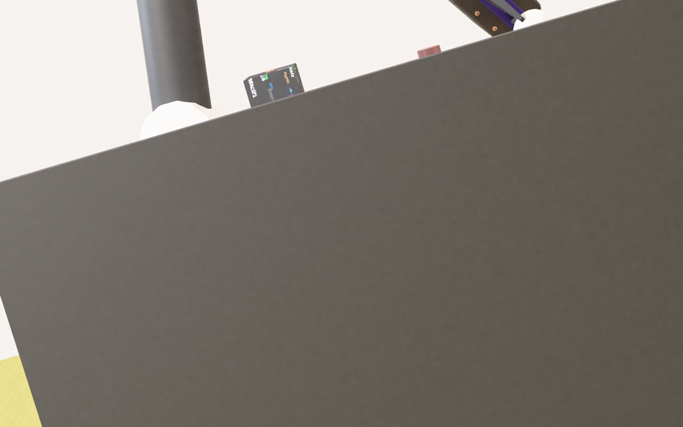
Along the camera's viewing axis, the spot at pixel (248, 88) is 2.33 meters out.
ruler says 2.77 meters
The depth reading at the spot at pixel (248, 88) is 2.77 meters.
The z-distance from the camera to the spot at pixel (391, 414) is 1.94 meters.
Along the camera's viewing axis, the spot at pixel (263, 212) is 1.91 meters out.
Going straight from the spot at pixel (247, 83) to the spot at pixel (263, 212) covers 0.88 meters.
